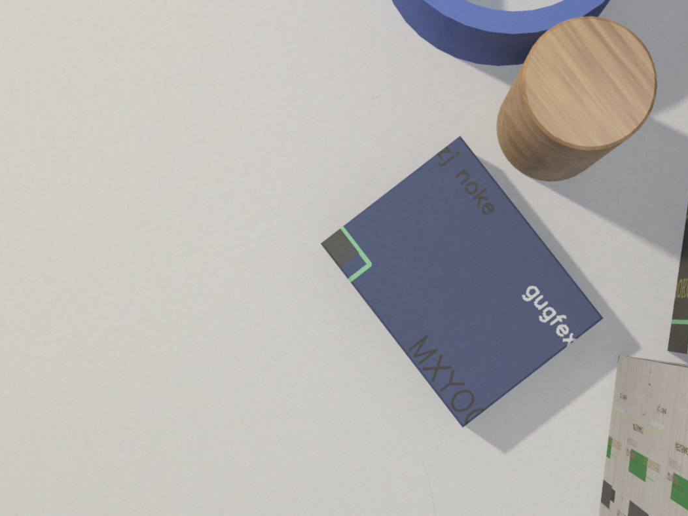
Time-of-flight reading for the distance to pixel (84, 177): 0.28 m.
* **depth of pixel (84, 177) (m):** 0.28
